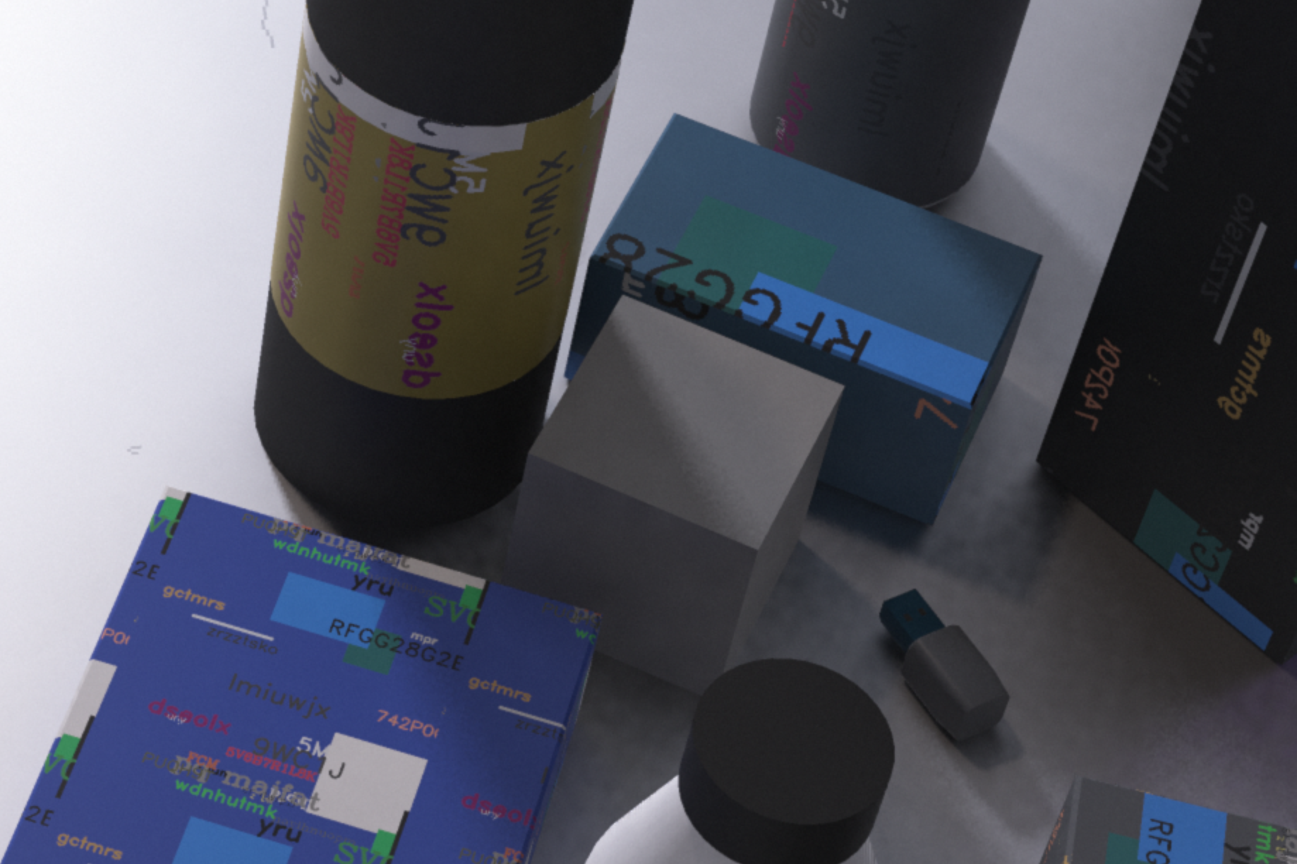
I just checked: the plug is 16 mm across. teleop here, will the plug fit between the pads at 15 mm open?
No.

